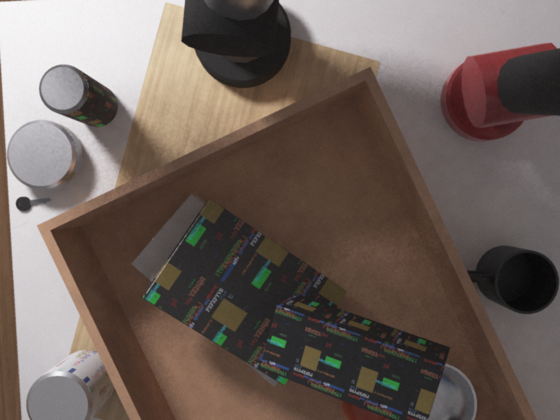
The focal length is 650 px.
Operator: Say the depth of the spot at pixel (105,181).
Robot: Approximately 0.825 meters
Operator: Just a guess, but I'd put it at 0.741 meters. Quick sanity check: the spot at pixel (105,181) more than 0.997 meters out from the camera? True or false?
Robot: False
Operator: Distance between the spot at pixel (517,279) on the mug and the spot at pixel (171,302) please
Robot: Approximately 0.431 meters
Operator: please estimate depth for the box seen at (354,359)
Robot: Approximately 0.661 meters
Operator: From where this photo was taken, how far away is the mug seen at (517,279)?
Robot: Approximately 0.822 meters
